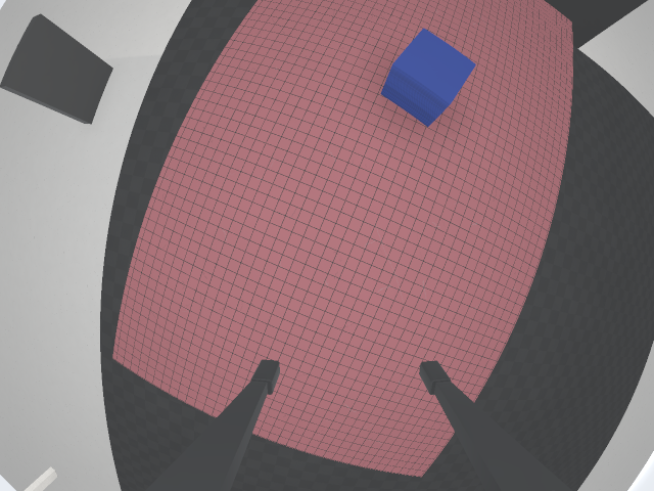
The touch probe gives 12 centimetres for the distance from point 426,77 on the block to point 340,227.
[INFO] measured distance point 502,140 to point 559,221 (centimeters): 9.4
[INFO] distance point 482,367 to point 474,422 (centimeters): 15.2
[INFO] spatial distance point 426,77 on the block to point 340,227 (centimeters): 12
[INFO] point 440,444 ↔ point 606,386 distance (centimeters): 25
